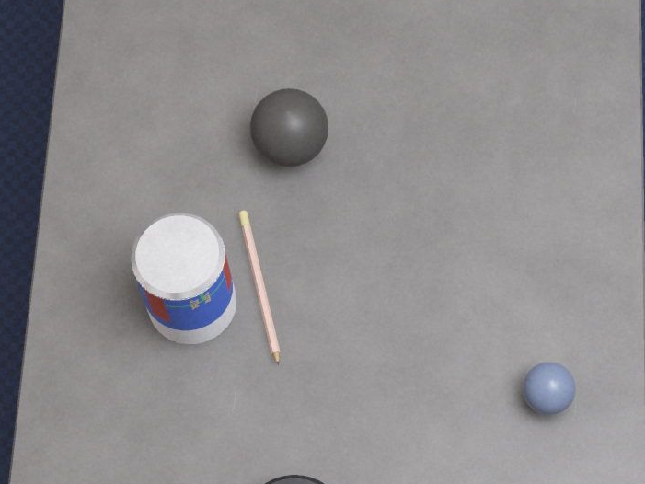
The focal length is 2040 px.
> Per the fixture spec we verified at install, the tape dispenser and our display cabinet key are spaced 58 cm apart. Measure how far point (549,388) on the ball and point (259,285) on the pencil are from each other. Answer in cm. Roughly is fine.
26
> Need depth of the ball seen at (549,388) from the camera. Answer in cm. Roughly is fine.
162
